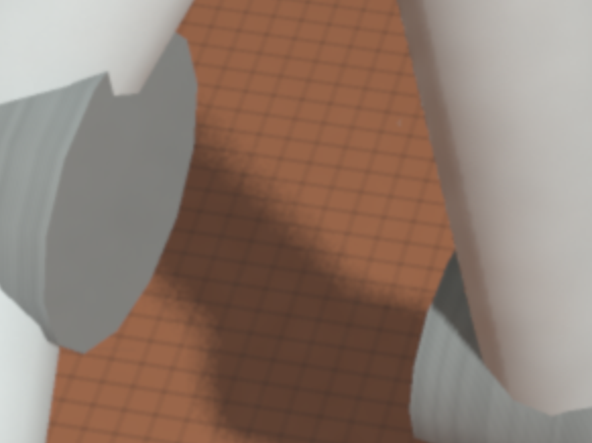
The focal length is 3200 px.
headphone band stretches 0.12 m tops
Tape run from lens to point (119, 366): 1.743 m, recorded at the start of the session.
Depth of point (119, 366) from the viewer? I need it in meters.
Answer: 1.743 m
